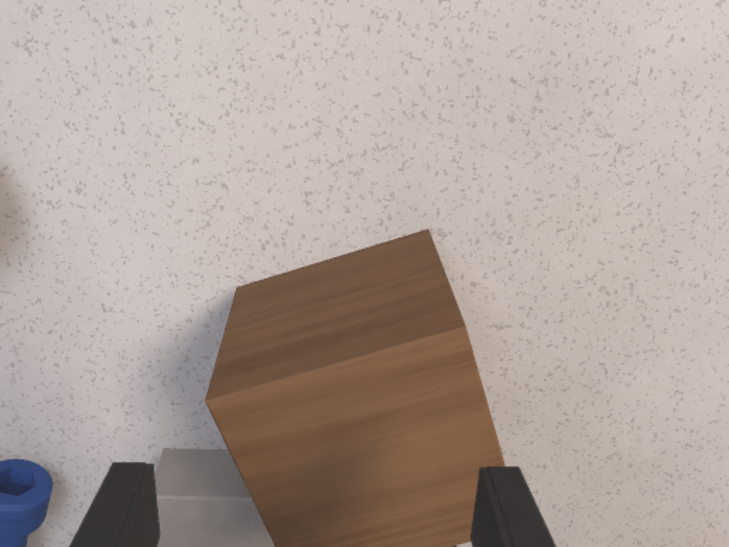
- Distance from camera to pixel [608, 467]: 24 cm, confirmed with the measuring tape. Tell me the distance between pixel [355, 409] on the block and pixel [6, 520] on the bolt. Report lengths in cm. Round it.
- approximately 13 cm
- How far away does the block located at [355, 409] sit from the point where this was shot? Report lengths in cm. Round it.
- approximately 15 cm
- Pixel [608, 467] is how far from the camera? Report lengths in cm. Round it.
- 24 cm
